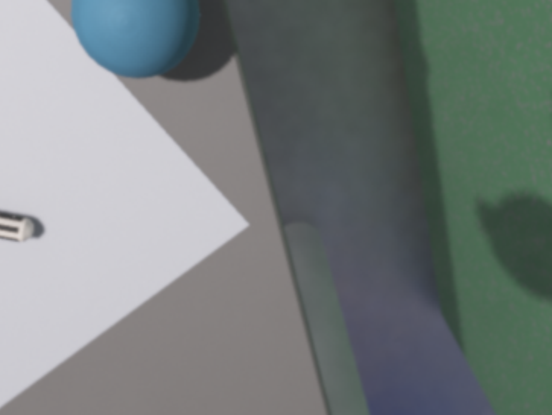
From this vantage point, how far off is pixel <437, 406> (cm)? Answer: 122.2 cm.
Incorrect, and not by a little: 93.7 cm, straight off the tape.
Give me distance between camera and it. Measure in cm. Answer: 93.7 cm.
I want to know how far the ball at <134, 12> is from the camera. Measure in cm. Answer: 17.1 cm.
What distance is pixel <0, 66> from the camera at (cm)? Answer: 21.6 cm.
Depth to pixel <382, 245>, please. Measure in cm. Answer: 81.3 cm.
